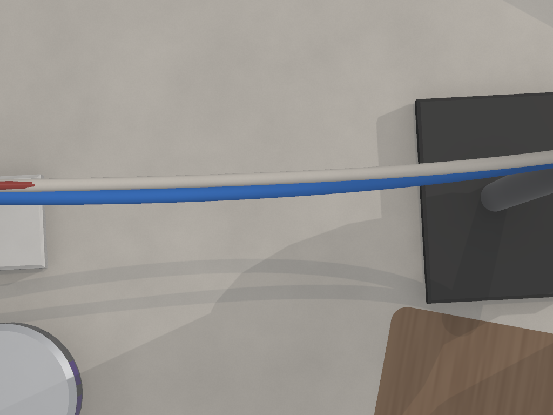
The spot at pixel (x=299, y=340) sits 89 cm from the camera.
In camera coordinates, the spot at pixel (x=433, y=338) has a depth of 89 cm.
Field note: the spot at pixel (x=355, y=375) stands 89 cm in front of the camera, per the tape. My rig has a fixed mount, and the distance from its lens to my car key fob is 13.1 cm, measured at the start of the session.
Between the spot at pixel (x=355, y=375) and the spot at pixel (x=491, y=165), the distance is 30.4 cm.
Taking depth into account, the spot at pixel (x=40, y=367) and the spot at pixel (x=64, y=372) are 1.4 cm apart.
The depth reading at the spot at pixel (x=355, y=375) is 89 cm.
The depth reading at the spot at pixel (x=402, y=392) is 88.9 cm.
